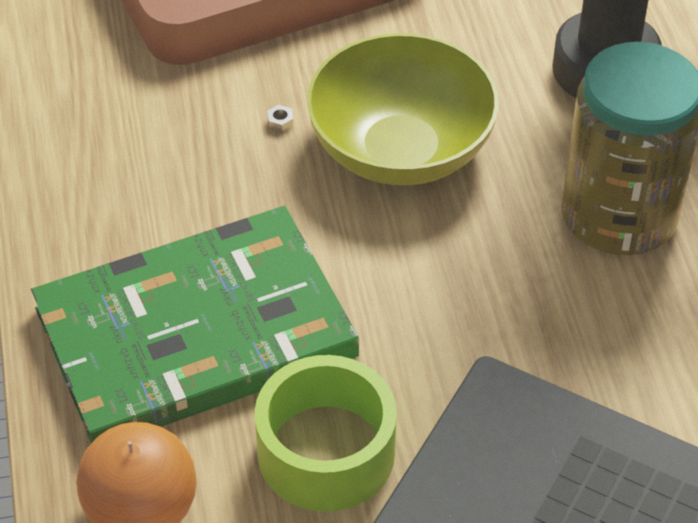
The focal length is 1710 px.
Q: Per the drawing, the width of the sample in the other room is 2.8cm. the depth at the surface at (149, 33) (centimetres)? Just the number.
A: 140
